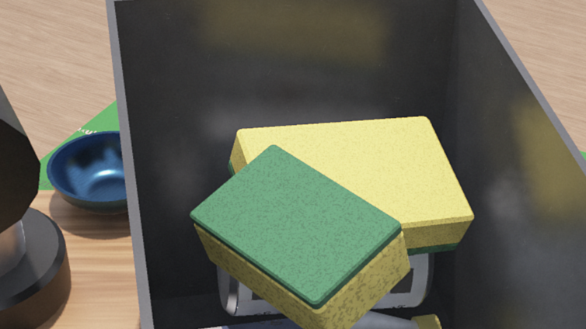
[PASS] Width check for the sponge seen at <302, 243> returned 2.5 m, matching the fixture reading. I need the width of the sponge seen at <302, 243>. 2.5 m can't be right. It looks like about 2.5 inches.
